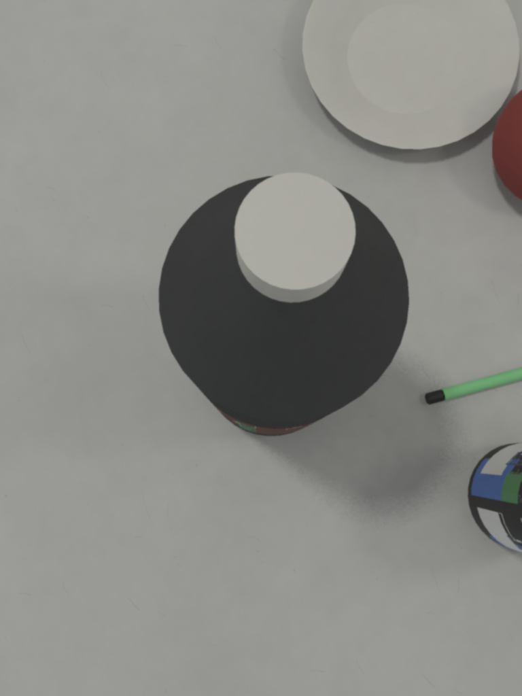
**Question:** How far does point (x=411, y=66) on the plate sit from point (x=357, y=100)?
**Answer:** Close to 46 mm.

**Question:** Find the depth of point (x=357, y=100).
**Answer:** About 513 mm from the camera.

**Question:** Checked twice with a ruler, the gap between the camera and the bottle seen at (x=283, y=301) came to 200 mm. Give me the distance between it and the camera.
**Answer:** Using the given value, 200 mm.

